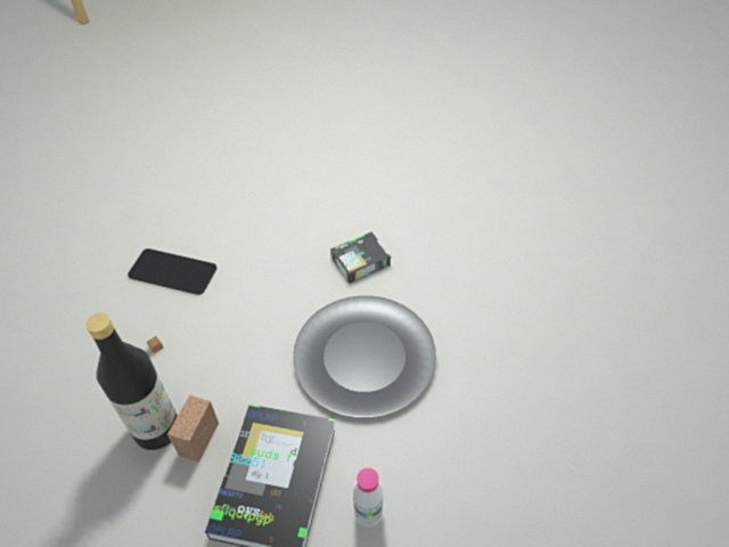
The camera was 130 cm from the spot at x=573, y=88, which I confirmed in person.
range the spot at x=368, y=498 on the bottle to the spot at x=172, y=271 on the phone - 48.2 cm
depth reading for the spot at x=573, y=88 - 130 cm
